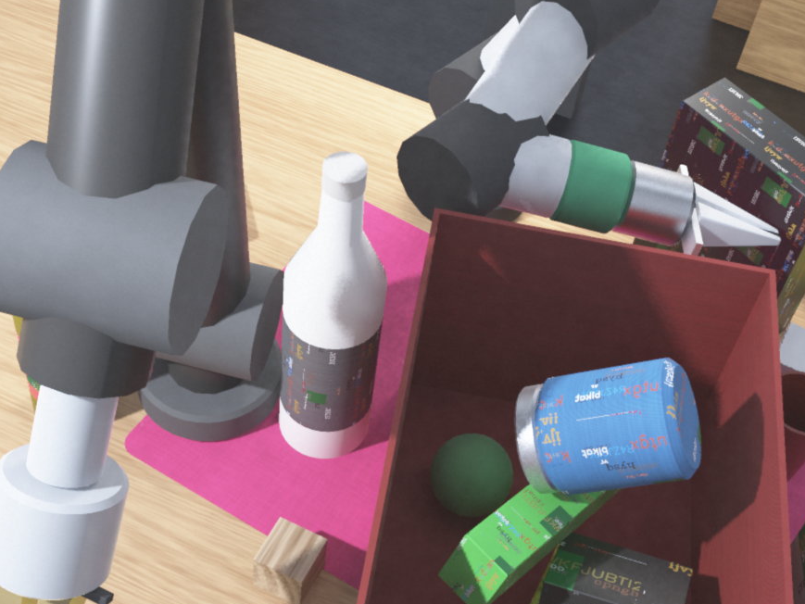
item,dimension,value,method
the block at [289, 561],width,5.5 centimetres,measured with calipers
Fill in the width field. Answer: 5.5 centimetres
